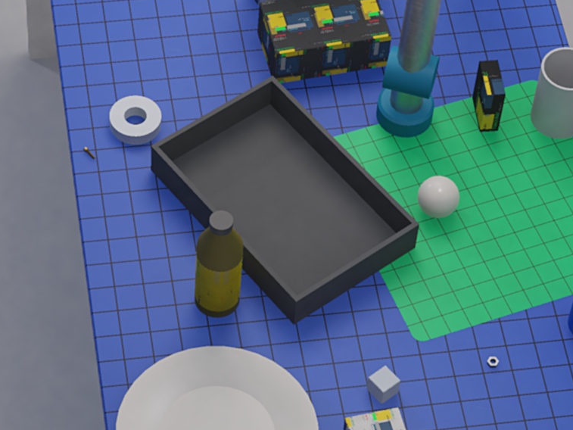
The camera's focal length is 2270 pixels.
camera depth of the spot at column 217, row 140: 3.15 m
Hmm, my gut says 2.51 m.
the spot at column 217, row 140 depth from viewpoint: 3.15 m
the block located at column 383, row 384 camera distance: 2.9 m
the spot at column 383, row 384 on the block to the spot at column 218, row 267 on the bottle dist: 0.26 m
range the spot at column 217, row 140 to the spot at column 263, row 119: 0.08 m
